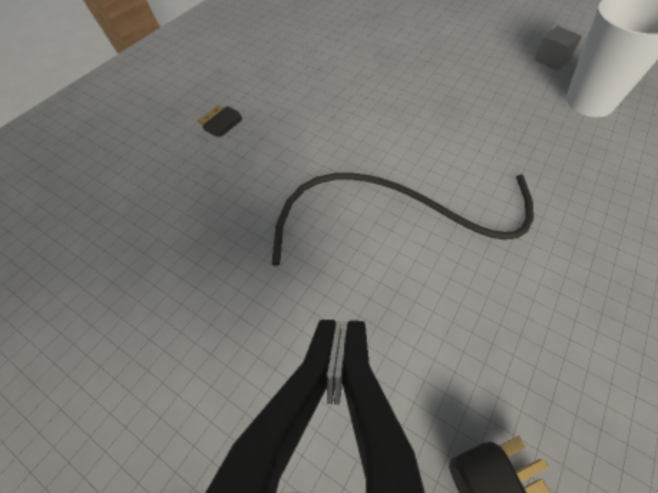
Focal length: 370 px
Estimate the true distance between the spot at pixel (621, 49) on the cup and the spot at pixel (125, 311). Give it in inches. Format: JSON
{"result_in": 17.8}
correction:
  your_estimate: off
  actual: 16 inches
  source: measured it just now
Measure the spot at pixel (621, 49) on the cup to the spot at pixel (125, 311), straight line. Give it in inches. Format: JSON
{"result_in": 16}
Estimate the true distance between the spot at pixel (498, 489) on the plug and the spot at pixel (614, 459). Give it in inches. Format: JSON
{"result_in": 3.2}
